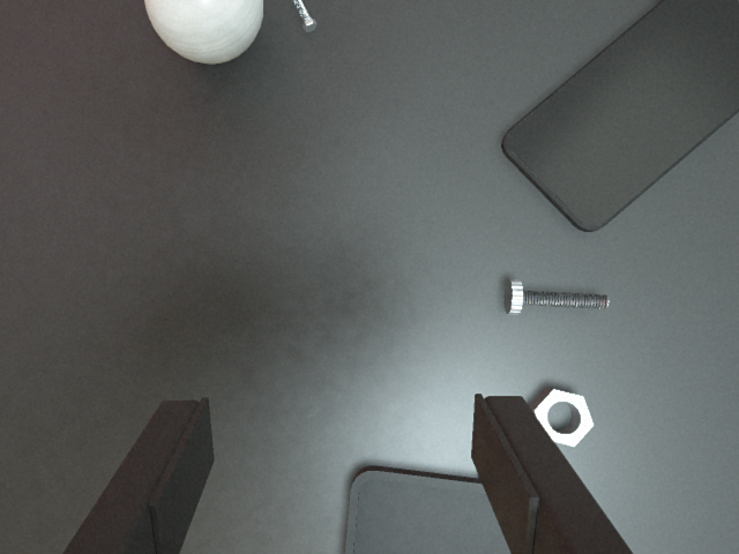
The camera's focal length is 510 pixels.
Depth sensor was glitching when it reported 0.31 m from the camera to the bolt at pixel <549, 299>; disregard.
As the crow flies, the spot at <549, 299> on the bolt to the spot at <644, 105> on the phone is 0.125 m.
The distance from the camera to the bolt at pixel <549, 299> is 0.279 m.
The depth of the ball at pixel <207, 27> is 0.267 m.
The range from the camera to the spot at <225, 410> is 0.287 m.
